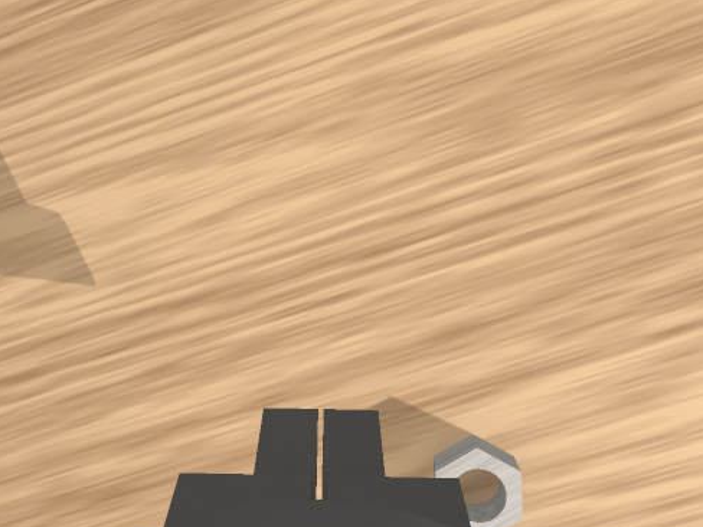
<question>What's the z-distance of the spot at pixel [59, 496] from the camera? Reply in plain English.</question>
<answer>Along the camera's viewing axis, the spot at pixel [59, 496] is 0.176 m out.</answer>
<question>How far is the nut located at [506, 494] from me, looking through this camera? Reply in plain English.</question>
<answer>In camera coordinates, the nut located at [506, 494] has a depth of 0.158 m.</answer>
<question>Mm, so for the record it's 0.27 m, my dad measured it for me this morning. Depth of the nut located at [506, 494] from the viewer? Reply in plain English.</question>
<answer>Along the camera's viewing axis, the nut located at [506, 494] is 0.27 m out.</answer>
